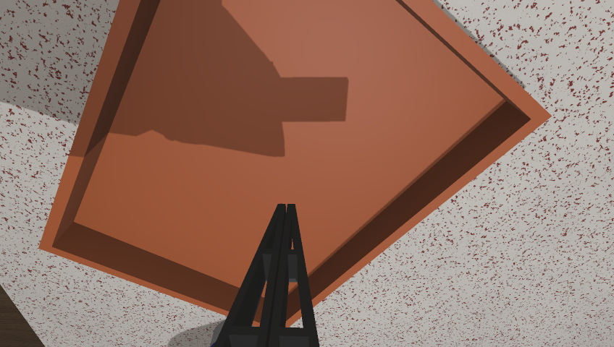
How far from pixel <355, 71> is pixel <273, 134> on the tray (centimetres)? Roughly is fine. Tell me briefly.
Straight-line distance, pixel <273, 134> on the tray to pixel <355, 71>: 5 centimeters.

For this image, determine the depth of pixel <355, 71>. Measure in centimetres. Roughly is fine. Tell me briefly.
The camera sees pixel <355, 71> at a depth of 14 centimeters.

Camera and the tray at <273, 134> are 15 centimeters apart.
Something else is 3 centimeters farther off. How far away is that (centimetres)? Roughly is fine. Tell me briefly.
It works out to 18 centimeters.

